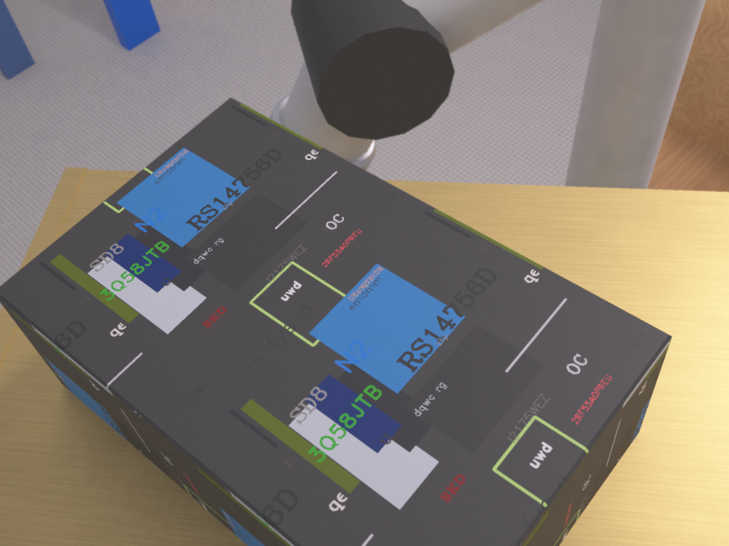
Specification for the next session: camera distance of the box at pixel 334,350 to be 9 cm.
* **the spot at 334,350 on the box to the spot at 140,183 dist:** 9 cm
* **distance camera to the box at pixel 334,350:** 23 cm
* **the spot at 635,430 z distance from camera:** 25 cm
